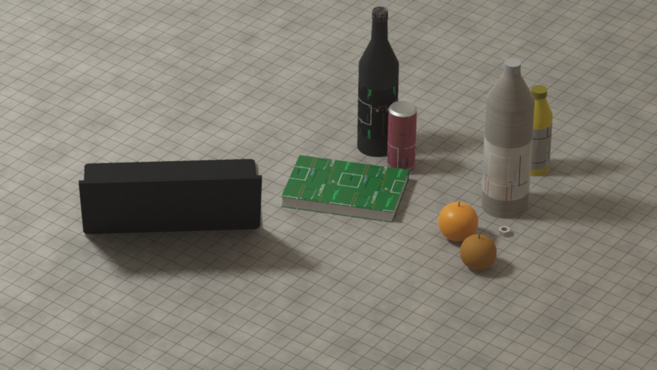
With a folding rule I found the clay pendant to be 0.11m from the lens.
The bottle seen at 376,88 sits 5.06m from the camera.
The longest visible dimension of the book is 0.22m.
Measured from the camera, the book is 5.02m away.
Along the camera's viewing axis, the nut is 4.93m out.
